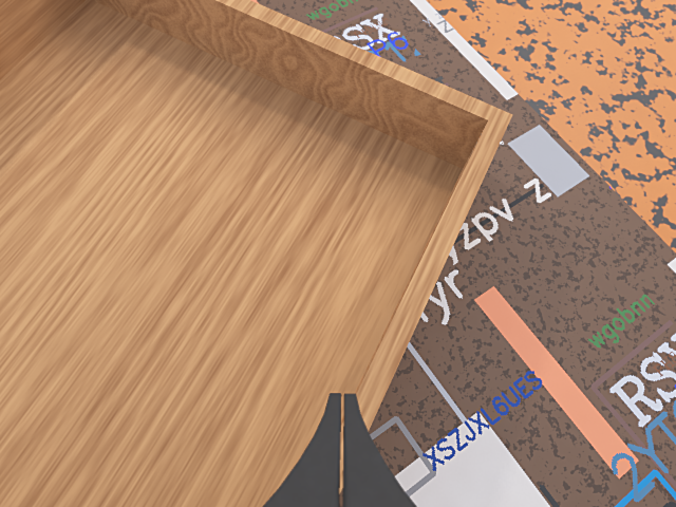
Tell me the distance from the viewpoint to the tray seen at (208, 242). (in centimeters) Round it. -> Roughly 21 cm.
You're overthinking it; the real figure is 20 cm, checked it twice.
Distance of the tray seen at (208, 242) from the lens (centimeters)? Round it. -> 20 cm.
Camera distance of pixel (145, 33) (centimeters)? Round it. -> Roughly 24 cm.
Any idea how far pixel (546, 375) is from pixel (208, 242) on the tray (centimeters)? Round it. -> Roughly 14 cm.
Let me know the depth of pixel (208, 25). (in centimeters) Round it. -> Roughly 22 cm.
